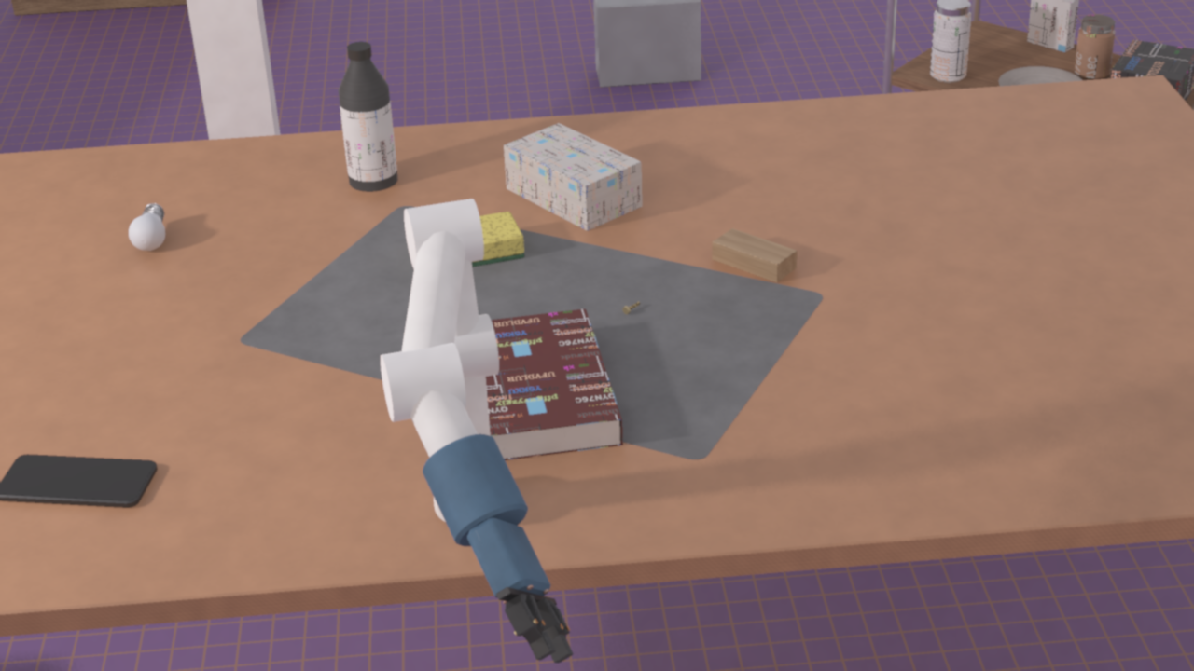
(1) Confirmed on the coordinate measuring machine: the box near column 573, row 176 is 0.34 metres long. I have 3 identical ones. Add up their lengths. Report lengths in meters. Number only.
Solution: 1.02
